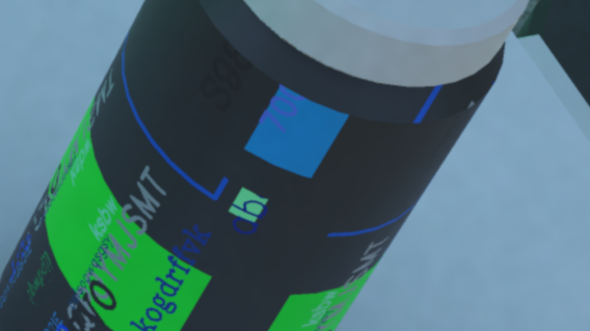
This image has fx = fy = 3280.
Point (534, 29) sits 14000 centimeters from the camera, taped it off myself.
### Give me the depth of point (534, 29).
I think there's been a mix-up: it looks like 108.6 centimeters, not 14000 centimeters.

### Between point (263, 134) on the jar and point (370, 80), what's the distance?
2.2 centimeters

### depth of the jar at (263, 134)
58.4 centimeters

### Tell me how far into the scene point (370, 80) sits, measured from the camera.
57.6 centimeters

